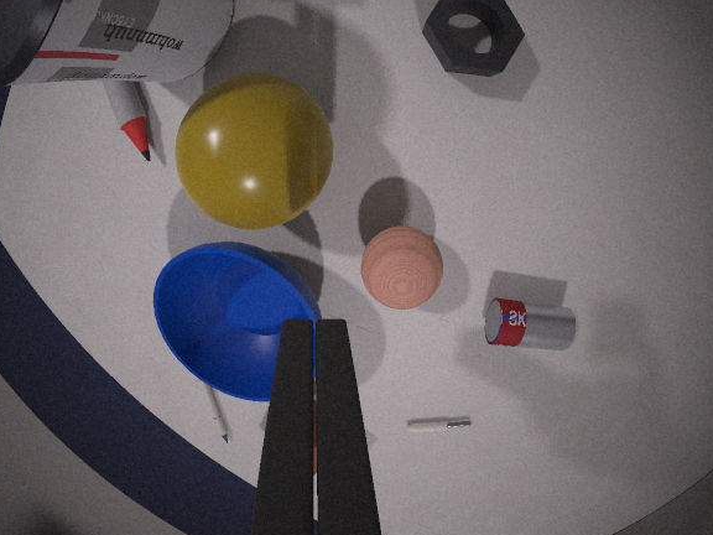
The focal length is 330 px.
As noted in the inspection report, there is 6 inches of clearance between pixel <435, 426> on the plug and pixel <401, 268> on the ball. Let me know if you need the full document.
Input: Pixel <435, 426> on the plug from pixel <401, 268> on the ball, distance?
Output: 6 inches
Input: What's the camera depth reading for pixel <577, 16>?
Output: 4.3 inches
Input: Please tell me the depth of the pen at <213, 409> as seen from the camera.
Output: 9.7 inches
